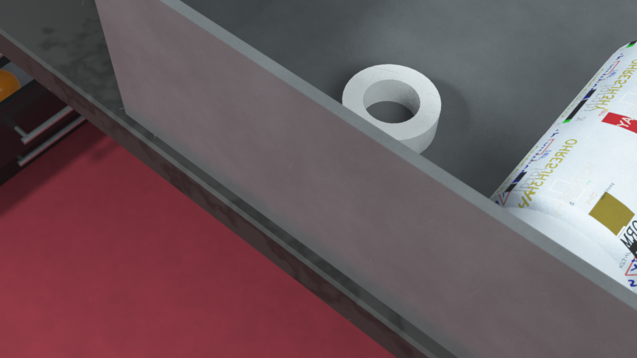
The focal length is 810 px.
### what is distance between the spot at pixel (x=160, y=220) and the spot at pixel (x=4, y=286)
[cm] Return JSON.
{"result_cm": 27.4}

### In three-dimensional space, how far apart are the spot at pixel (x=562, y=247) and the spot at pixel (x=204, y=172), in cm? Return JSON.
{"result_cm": 22.2}

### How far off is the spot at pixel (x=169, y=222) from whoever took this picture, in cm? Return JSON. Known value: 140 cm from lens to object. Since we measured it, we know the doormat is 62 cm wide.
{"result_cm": 140}

